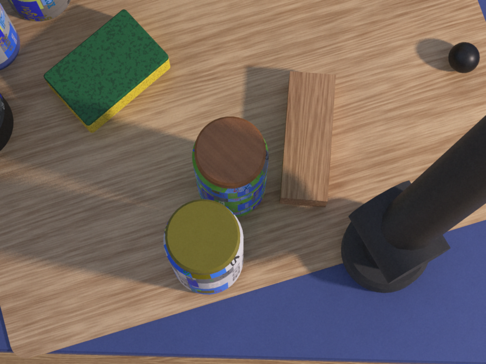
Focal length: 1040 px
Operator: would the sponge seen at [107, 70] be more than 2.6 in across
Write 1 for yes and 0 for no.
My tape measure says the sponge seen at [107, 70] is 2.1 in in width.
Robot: 0
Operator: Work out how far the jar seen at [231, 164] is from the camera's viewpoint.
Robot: 25.1 in
